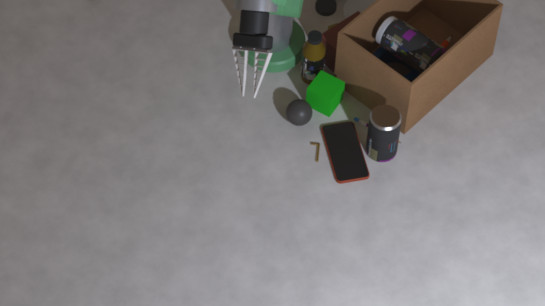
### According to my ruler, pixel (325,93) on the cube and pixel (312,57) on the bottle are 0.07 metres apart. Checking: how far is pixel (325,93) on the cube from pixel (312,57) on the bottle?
0.07 metres.

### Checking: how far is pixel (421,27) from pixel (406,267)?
0.53 metres.

